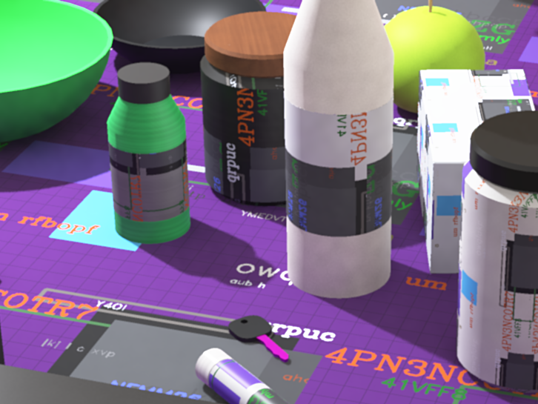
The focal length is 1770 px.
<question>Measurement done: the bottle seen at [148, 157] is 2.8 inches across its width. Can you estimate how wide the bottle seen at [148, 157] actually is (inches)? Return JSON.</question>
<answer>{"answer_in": 2.8}</answer>
